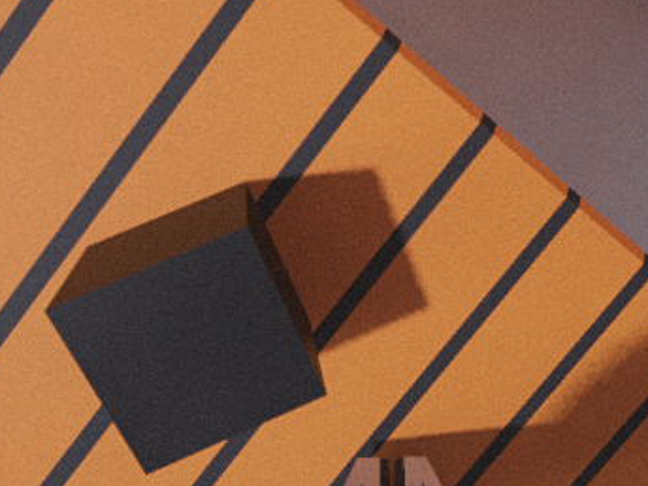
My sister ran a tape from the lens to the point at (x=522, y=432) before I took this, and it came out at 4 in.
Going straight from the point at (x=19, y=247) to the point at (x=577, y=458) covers 3 in.
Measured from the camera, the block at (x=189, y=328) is 3 in away.
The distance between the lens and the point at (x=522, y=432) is 4 in.
